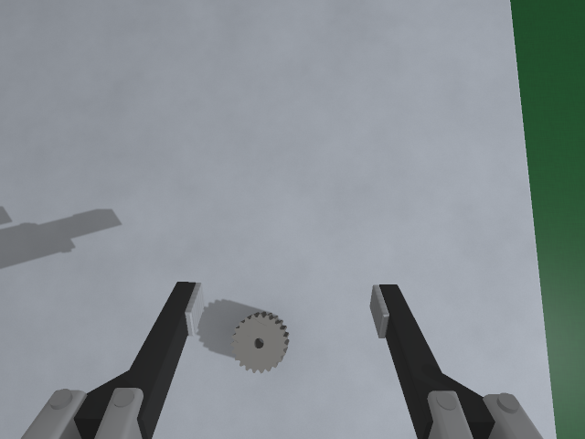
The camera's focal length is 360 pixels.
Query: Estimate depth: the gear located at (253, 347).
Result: That's 23.7cm.
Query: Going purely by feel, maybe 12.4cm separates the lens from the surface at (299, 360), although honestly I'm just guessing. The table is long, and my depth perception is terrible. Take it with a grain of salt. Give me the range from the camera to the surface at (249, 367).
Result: Somewhere near 23.5cm.
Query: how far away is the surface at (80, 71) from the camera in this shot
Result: Close to 30.8cm.
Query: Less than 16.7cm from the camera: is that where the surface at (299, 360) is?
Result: No.
